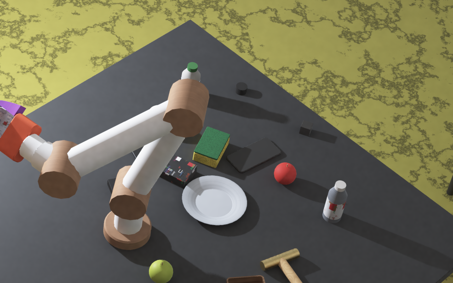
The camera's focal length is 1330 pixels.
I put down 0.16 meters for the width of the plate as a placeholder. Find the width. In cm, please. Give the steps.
Distance from the camera ~ 366.7 cm
Opposite edges: (182, 200), (246, 200)
Size in the image = 246 - 182 = 64 px
Real size = distance from the camera * size in the image / focal length = 366.7 * 64 / 1330 = 17.6 cm
